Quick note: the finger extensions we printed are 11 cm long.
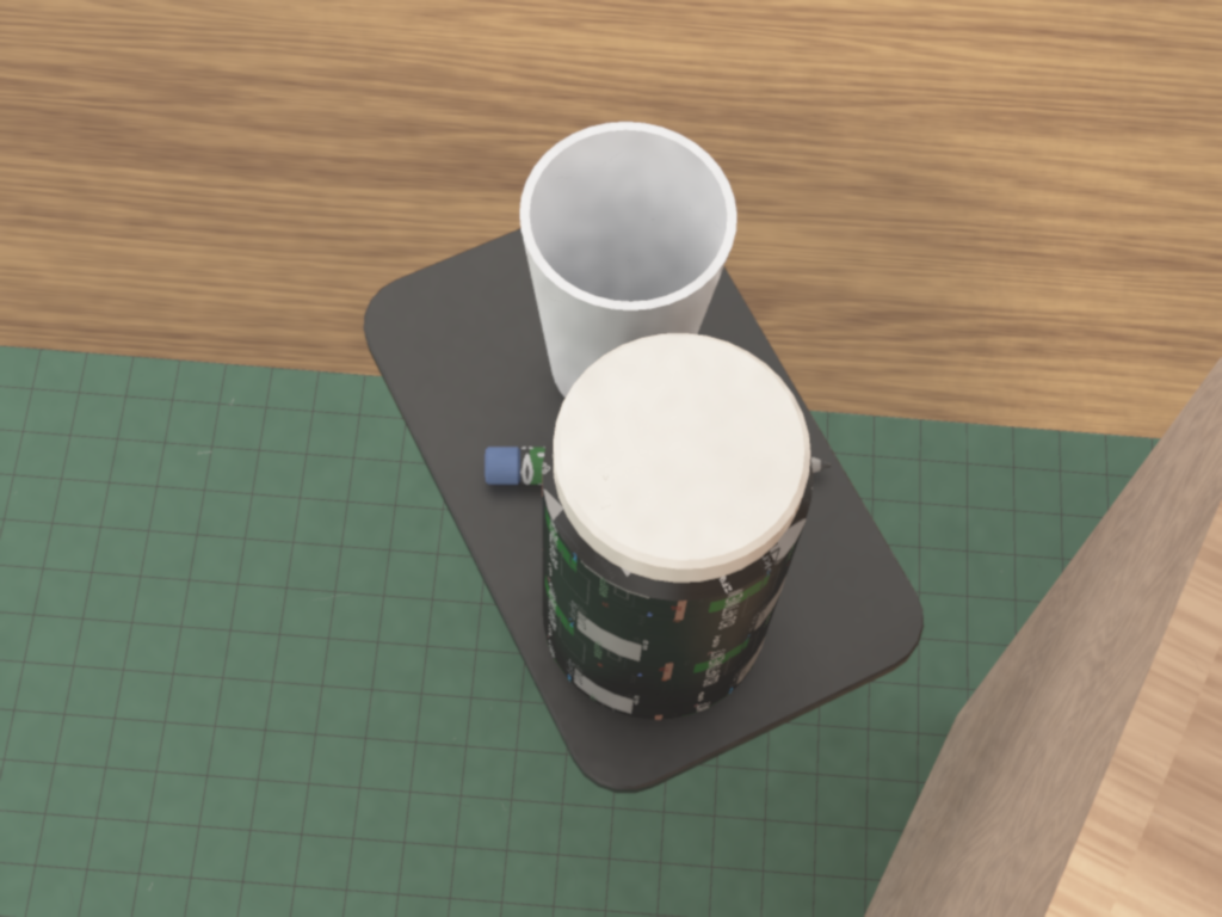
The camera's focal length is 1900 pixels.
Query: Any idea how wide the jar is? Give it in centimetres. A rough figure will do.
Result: ~8 cm
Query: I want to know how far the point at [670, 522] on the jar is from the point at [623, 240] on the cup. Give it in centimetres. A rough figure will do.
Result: ~19 cm
